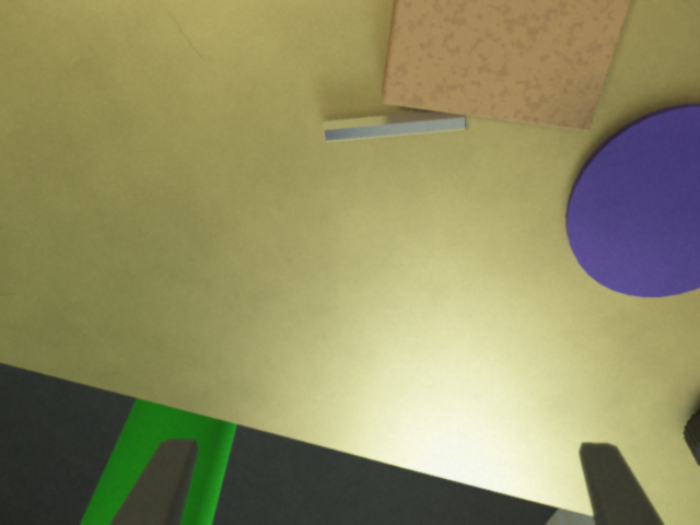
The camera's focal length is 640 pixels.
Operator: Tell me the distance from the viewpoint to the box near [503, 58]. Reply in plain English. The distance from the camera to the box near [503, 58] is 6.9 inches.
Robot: Measured from the camera, the box near [503, 58] is 6.9 inches away.
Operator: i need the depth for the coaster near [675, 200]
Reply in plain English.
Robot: The depth of the coaster near [675, 200] is 8.4 inches.
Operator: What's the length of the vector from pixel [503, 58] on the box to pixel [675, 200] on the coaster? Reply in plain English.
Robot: The distance from pixel [503, 58] on the box to pixel [675, 200] on the coaster is 3.4 inches.
